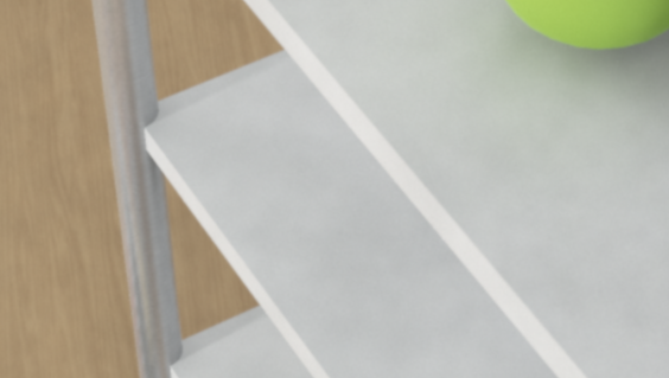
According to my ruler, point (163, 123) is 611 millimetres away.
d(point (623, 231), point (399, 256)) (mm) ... 151
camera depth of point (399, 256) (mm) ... 575
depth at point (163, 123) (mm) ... 611
